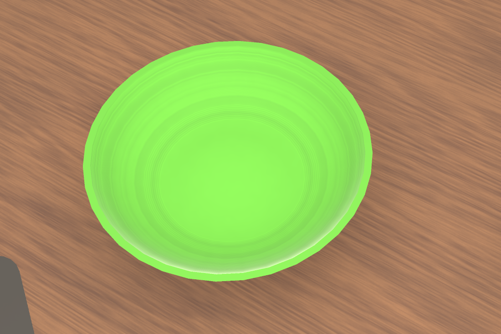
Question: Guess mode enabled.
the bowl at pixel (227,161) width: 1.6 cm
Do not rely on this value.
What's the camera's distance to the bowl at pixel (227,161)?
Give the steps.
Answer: Actual size ≈ 12.0 cm
Edges: (83, 168), (372, 153)
Size in the image = √((372 - 83)² + (168 - 153)²) = 289 px
Focal length ≈ 740 px
Depth = focal length × actual size / size in the image = 740 × 12.0 / 289 = 30.7 cm
